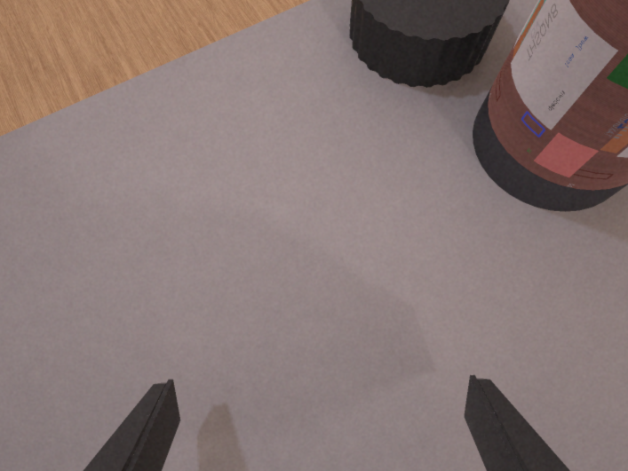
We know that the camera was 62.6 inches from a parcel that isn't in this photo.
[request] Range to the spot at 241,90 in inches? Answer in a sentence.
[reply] It's 6.1 inches away.
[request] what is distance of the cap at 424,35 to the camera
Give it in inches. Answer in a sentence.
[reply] Its depth is about 5.3 inches.
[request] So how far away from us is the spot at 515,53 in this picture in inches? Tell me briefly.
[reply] About 4.5 inches from the camera.
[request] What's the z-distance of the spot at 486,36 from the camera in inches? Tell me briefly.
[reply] Approximately 5.6 inches.
